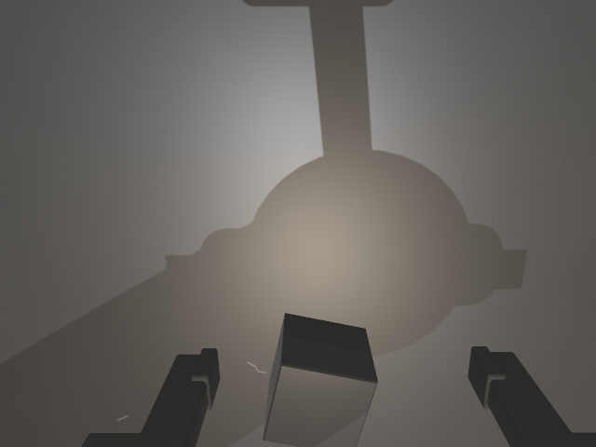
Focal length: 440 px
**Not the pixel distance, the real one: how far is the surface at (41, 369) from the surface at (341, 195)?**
~179mm

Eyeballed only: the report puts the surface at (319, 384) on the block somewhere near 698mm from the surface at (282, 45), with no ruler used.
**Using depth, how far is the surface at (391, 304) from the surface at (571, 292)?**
~85mm

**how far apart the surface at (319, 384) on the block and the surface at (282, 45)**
~138mm

